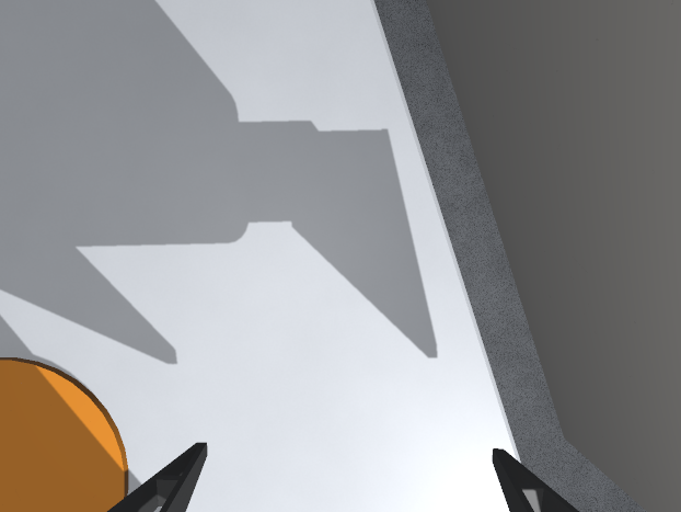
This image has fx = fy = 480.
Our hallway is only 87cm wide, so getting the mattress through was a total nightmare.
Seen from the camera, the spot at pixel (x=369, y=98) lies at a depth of 19.8cm.
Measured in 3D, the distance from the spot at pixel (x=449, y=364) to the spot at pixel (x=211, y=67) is 15.8cm.
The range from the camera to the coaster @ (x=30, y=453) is 19.9cm.
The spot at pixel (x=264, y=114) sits 19.8cm from the camera.
